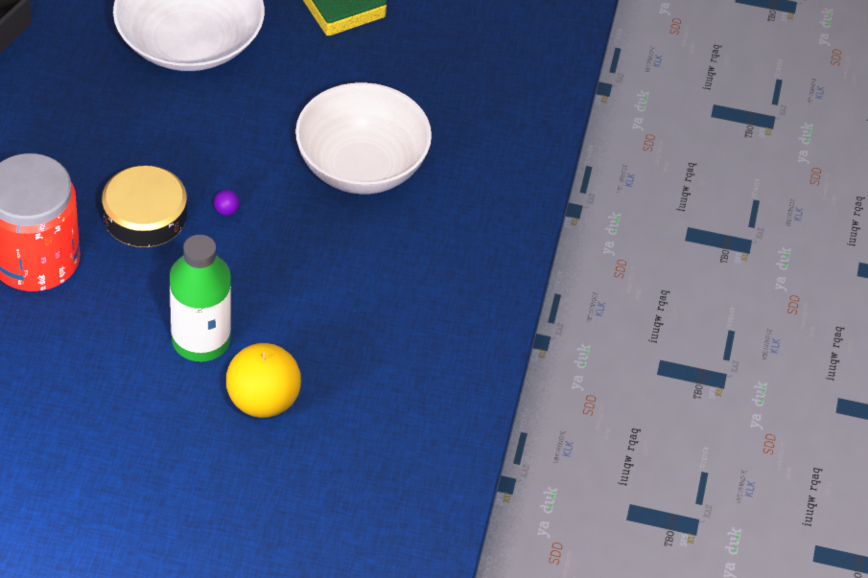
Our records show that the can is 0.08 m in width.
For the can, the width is 0.08 m.
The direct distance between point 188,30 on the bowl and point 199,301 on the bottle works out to 0.43 m.
